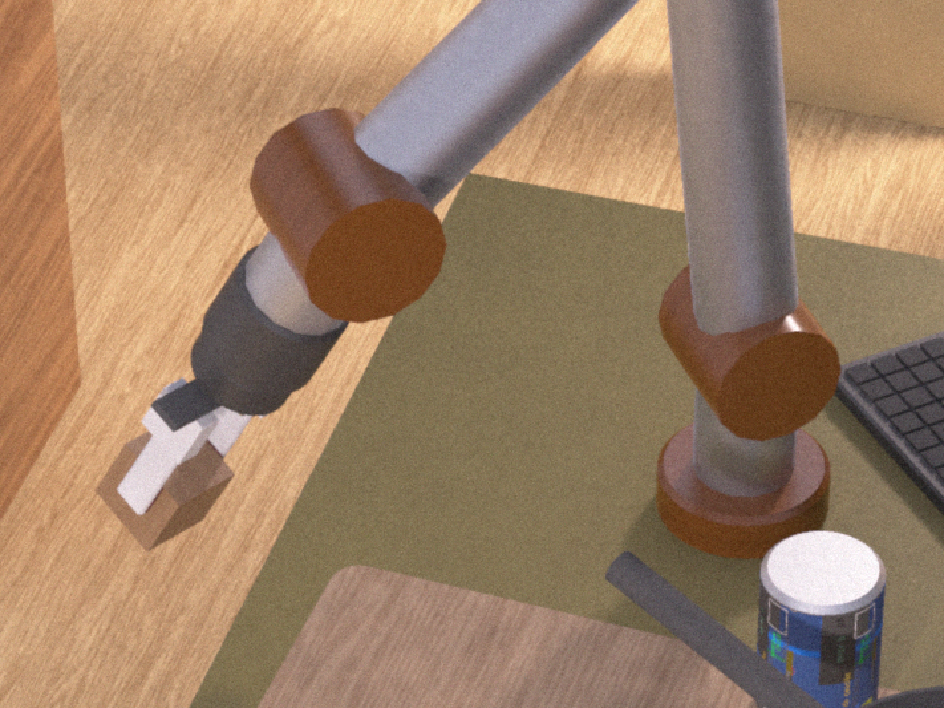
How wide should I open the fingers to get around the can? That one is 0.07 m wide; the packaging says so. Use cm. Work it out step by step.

Physical size = 7.0 cm (from the question)
Answer: 7.0 cm
